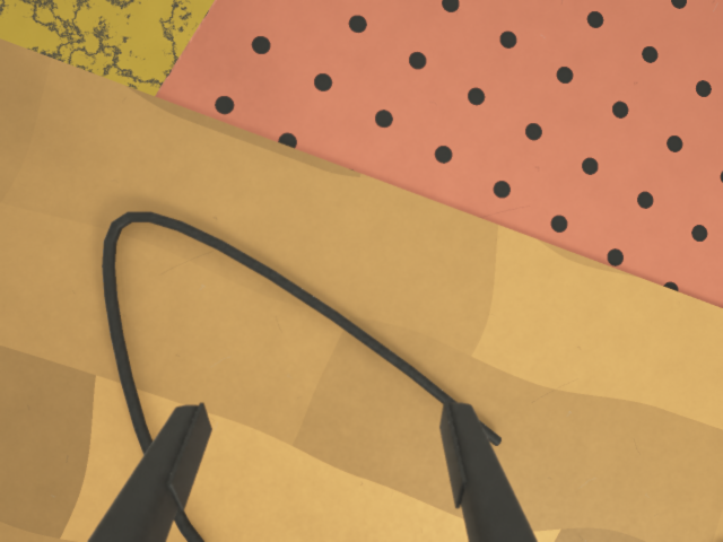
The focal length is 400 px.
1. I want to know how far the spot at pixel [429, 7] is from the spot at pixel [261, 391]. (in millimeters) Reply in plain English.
My estimate is 177 millimetres.
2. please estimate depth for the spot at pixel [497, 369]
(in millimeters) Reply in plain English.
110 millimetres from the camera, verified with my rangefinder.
That's given as 110 millimetres.
